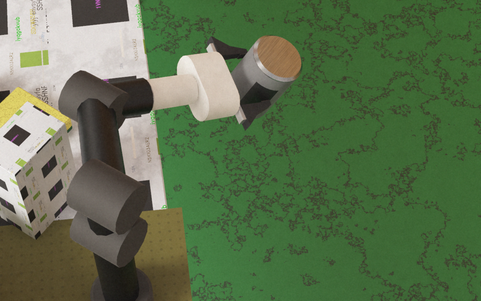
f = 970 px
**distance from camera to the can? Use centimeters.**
About 127 cm from the camera.

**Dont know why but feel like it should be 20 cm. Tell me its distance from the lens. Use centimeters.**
I'd estimate 127 cm.

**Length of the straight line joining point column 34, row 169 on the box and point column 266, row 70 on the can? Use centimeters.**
roughly 33 cm

